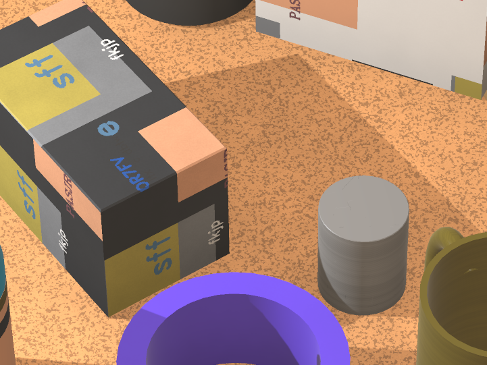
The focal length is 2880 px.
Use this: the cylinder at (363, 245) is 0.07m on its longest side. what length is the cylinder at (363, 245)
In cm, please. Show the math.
Actual size = 7.0 cm (given)
No estimate is needed, so the answer is 7.0 cm.
